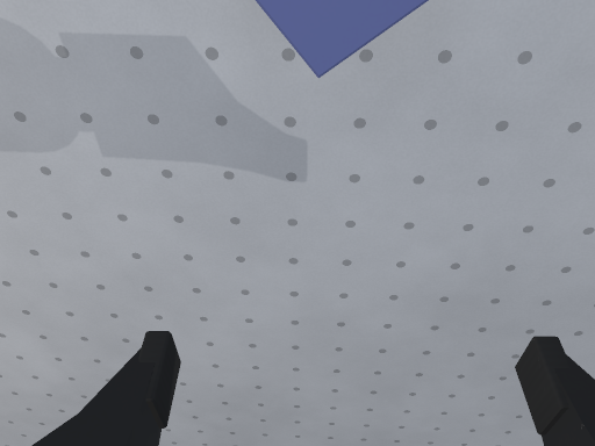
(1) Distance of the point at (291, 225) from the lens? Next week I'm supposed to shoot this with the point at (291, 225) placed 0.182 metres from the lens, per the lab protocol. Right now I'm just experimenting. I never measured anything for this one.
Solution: 0.176 metres
